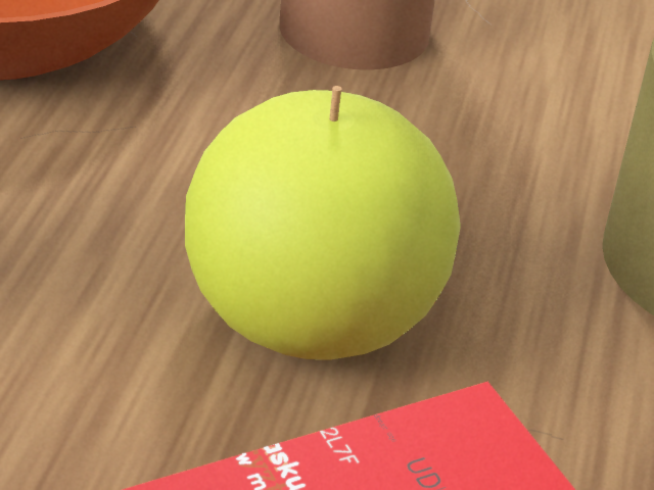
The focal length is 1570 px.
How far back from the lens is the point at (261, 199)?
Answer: approximately 424 mm
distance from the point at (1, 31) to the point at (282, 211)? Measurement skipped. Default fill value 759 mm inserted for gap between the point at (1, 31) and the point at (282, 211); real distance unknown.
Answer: approximately 148 mm
